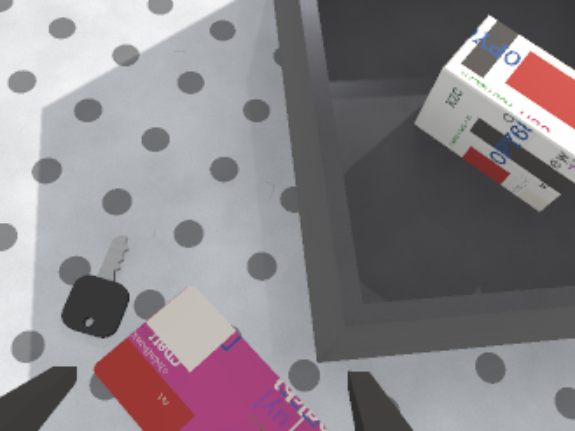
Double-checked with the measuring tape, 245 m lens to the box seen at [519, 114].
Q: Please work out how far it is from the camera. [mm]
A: Roughly 245mm. The 245 m figure must have the wrong number or unit.
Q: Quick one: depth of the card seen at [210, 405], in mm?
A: 235mm.
